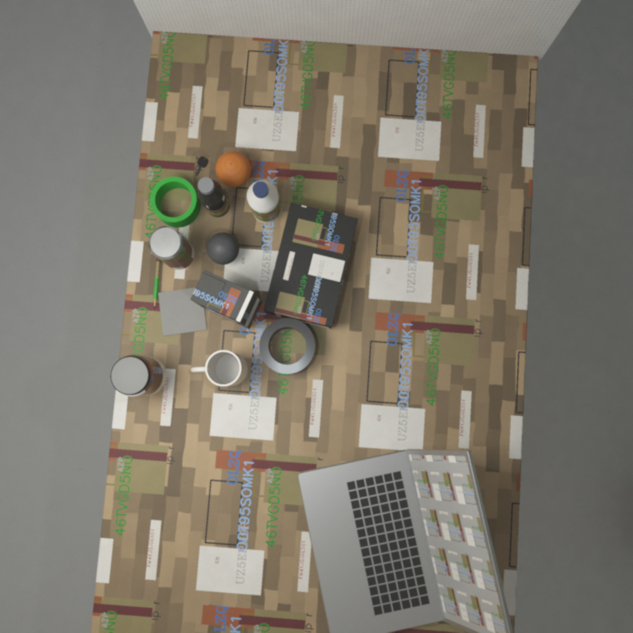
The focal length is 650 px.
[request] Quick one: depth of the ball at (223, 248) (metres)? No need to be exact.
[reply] 1.3
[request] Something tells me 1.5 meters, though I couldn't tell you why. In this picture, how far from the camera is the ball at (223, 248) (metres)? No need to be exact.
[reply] 1.3
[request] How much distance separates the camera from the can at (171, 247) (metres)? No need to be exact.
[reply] 1.2
